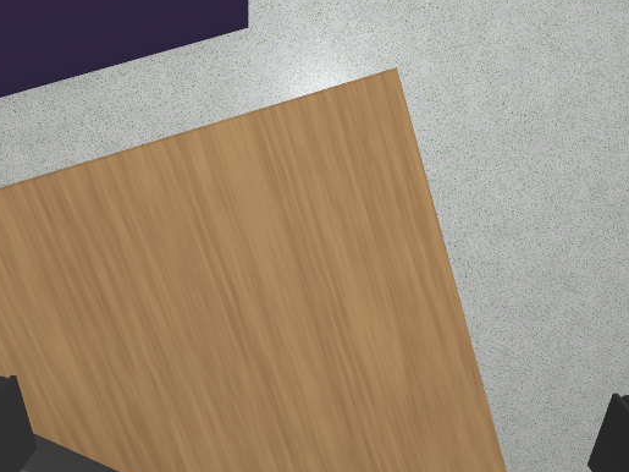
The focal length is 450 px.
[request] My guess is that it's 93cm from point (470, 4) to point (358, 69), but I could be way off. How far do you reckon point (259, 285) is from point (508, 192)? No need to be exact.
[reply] 110cm
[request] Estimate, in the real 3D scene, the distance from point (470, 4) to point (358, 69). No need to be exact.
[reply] 34cm
